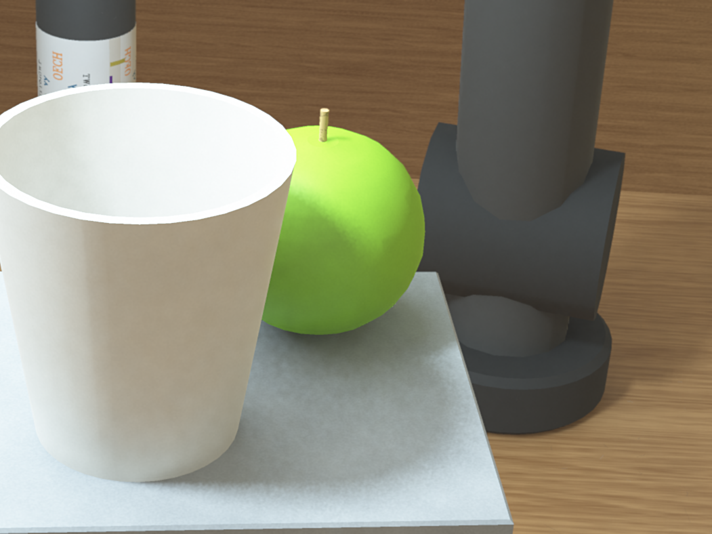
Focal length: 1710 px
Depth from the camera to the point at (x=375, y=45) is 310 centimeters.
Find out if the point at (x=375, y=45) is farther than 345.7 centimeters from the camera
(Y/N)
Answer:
N
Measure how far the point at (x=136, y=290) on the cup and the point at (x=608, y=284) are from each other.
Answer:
68 centimeters
